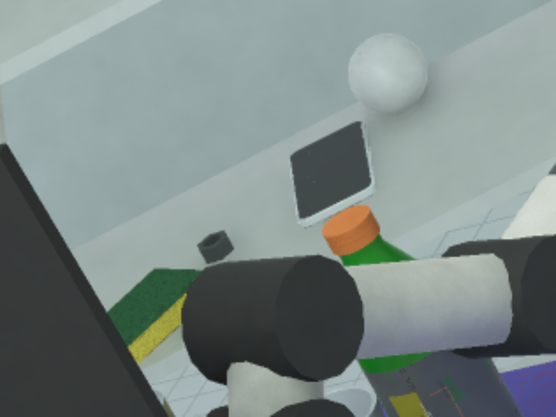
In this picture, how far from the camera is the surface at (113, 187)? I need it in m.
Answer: 5.94
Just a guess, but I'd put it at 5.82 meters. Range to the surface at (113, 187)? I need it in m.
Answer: 5.94
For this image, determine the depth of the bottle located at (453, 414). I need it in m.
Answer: 2.92
